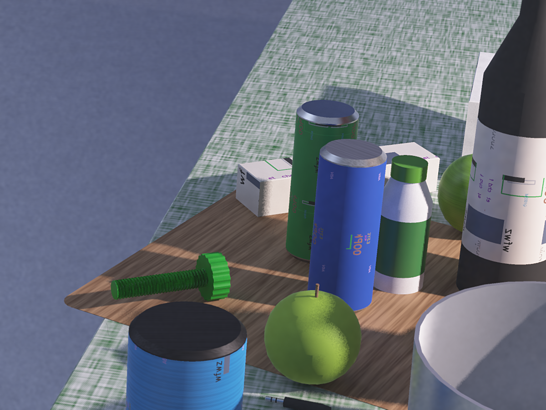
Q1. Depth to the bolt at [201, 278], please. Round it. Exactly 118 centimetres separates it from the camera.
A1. It's 118 centimetres away.

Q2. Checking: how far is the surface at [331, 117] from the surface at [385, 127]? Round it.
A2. Straight line: 39 centimetres.

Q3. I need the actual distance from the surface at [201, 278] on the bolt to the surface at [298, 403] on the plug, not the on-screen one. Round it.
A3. 18 centimetres

